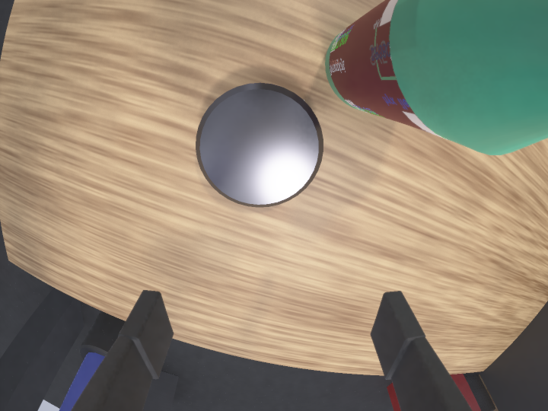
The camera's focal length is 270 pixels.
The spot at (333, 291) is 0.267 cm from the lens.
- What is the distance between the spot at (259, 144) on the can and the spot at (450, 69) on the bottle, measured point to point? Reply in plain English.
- Close to 0.128 m.
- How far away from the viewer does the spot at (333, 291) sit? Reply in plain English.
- I think there's been a mix-up: it looks like 0.267 m, not 0.267 cm.
